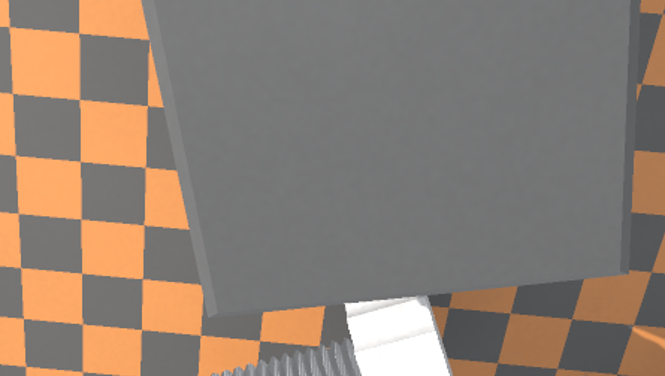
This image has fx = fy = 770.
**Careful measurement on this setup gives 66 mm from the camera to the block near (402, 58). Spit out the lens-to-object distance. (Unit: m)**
0.066 m.

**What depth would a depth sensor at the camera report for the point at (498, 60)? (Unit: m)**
0.067 m.

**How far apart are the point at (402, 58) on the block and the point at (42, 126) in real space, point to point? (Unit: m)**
0.066 m.

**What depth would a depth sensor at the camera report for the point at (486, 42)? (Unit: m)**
0.066 m.

